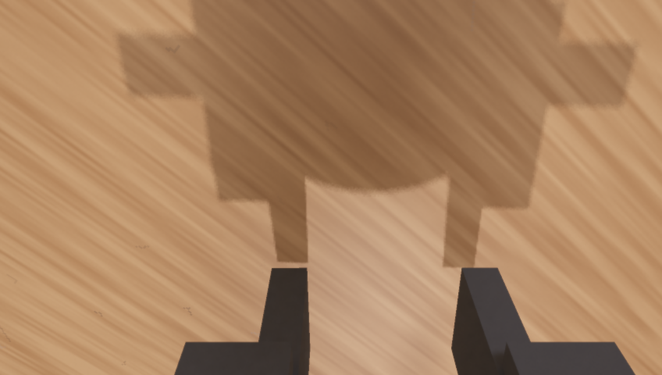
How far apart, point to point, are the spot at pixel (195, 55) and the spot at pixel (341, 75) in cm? Approx. 3.1 cm.
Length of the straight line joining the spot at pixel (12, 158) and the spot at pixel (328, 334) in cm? Approx. 9.1 cm.
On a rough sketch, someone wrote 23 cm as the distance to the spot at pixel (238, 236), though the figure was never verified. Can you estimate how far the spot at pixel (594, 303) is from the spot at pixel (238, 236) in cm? Approx. 9.4 cm.
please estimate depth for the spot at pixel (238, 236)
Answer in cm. Approx. 13.2 cm.
